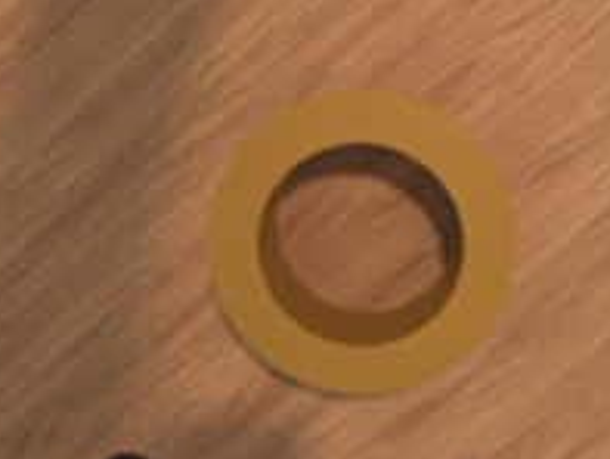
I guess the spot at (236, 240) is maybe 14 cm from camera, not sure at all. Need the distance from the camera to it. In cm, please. About 31.3 cm.
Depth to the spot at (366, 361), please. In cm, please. It's about 31.5 cm away.
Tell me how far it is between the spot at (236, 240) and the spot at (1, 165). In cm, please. Just about 13.2 cm.
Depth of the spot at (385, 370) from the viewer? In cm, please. It's about 31.5 cm away.
